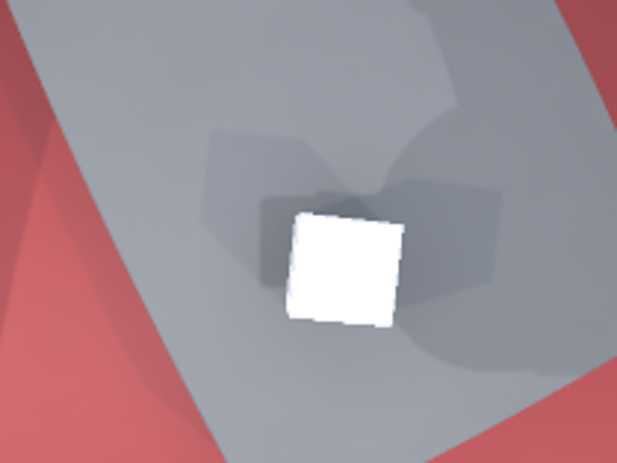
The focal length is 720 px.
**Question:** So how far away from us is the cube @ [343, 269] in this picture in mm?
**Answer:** 224

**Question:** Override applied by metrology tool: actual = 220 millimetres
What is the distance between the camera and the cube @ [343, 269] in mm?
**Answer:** 220

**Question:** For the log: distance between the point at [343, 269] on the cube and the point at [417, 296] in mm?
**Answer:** 46

